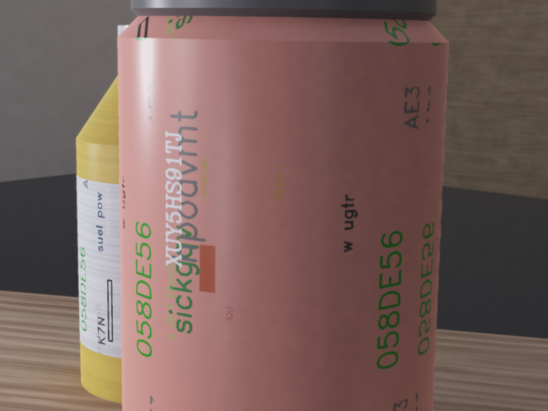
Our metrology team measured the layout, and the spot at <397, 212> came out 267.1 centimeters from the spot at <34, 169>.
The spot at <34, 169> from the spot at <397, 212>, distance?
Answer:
267.1 centimeters
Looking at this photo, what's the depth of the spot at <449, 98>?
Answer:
270 centimeters
